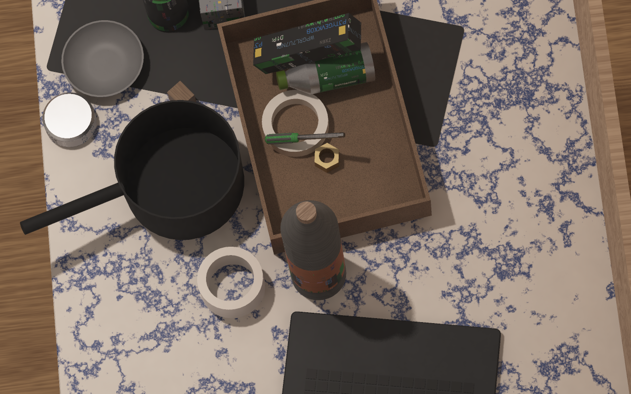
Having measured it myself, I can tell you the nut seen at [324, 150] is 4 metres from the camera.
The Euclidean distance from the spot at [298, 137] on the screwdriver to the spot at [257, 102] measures 0.11 metres.
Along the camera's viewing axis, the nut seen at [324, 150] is 4 metres out.
